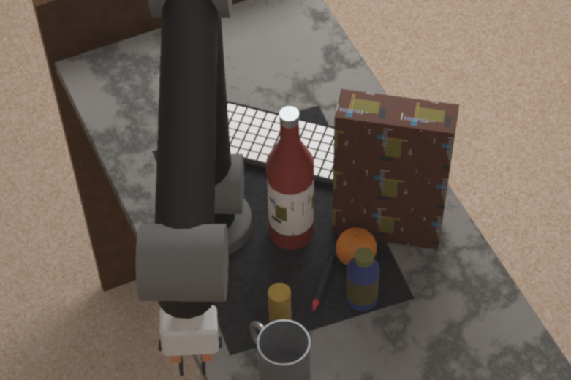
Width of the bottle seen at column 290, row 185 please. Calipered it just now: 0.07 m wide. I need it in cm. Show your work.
Actual size ≈ 7.0 cm (from the question)
Answer: 7.0 cm
